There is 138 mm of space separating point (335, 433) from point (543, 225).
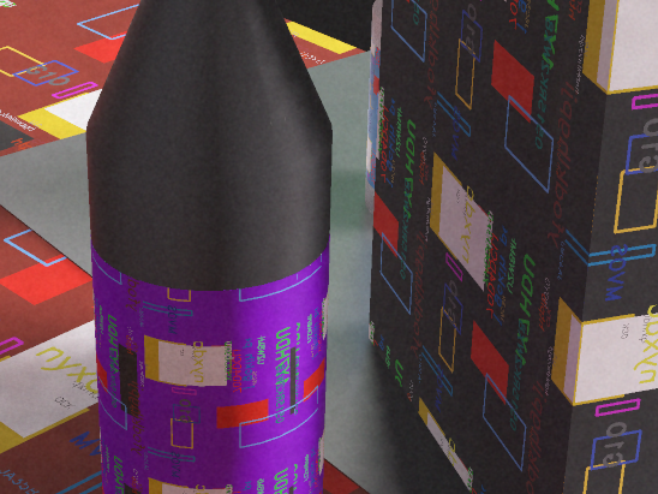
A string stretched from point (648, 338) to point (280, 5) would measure 1727 mm.
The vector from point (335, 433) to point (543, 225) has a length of 138 mm.
